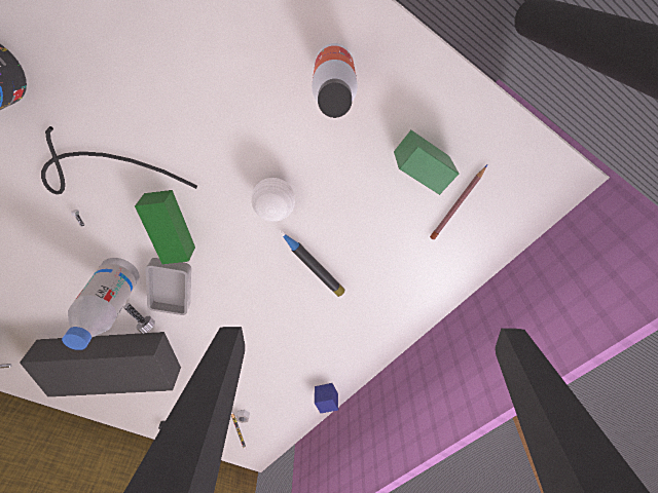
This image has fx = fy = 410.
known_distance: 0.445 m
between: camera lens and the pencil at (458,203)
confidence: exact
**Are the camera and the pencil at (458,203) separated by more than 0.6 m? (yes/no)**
no

